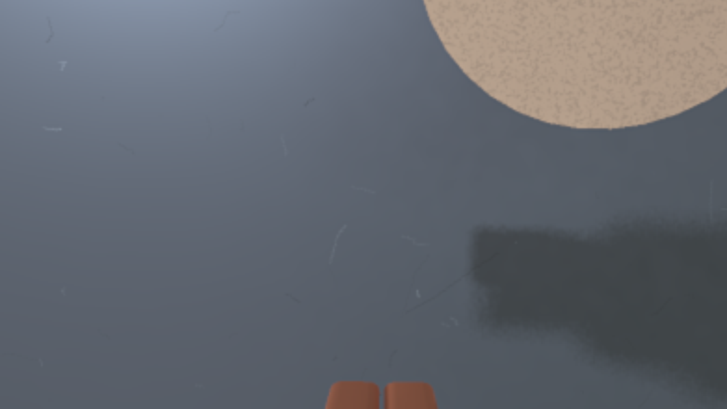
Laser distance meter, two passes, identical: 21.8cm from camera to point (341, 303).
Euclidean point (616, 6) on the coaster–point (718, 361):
10.7cm
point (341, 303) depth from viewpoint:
21.8cm
